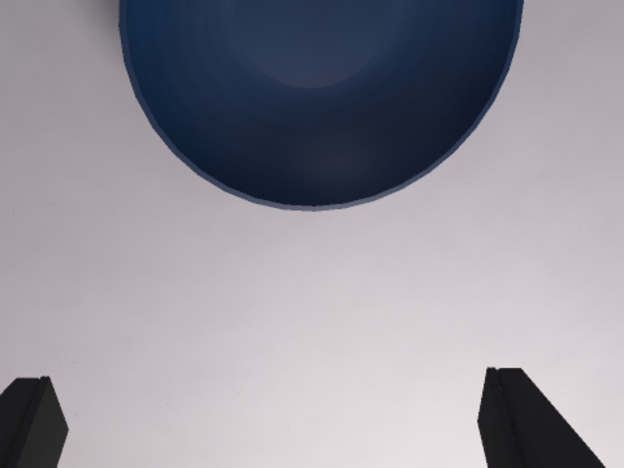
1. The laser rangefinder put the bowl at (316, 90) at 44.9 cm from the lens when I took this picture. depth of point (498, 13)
About 40.8 cm
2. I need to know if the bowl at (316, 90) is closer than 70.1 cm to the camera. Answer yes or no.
Yes
